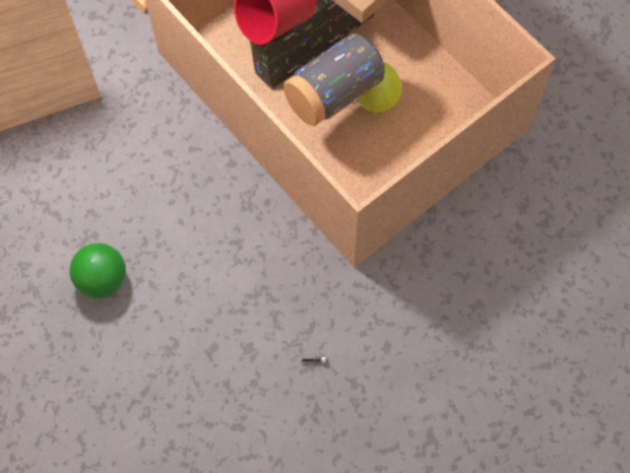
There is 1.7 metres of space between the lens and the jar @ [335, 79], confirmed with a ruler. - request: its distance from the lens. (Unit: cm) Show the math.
Depth = 170.0 cm (your figure)
There's nothing to calculate: the depth is 170.0 cm.
